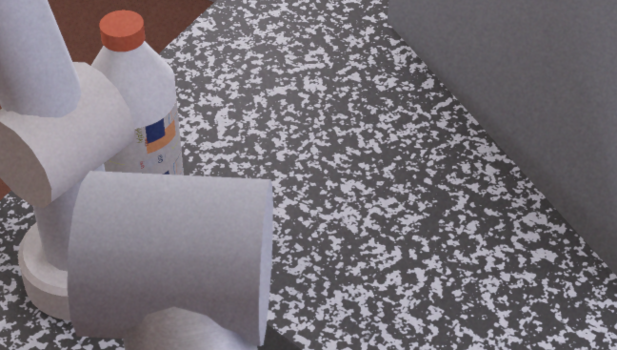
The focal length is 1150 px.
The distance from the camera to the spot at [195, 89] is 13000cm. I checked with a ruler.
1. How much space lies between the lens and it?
About 99.4cm, going by the photo. Is 13000cm a typo?
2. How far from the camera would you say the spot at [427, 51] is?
Close to 101cm.
